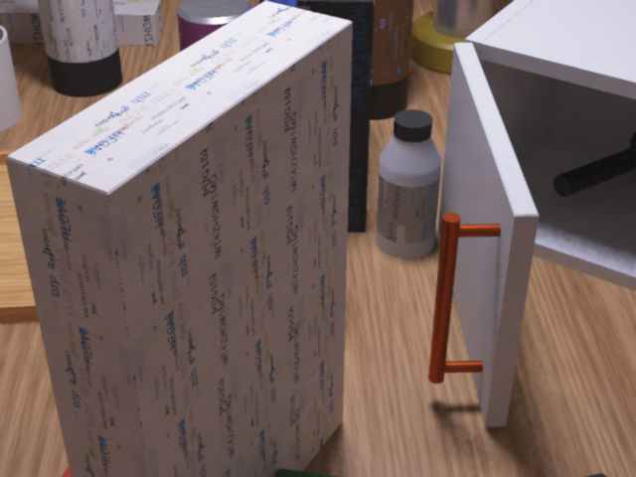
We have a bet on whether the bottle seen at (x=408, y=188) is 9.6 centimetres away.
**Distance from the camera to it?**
~78.3 centimetres

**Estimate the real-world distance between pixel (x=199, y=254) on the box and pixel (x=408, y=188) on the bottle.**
~36.3 centimetres

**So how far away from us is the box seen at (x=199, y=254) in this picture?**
~44.6 centimetres

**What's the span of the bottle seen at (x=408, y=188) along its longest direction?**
~12.3 centimetres

